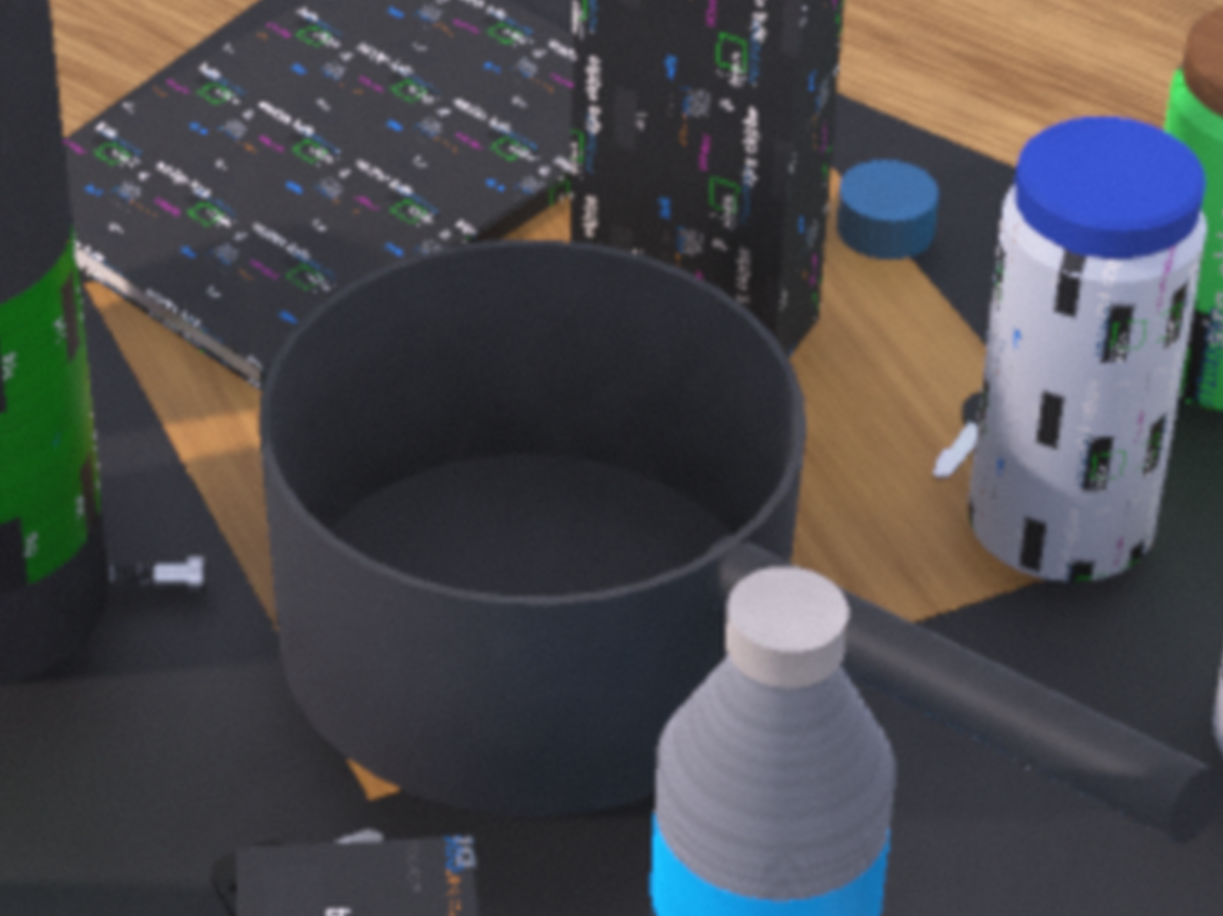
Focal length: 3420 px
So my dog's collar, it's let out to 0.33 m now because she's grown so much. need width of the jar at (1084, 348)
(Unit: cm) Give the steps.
Distance from the camera ≈ 107.4 cm
Endpoints: (992, 334), (1180, 361)
Size in pixels = √((1180 − 992)² + (361 − 334)²) = 190 px
Physical size = distance from the camera × size in pixels / focal length = 107.4 × 190 / 3420 = 6.0 cm
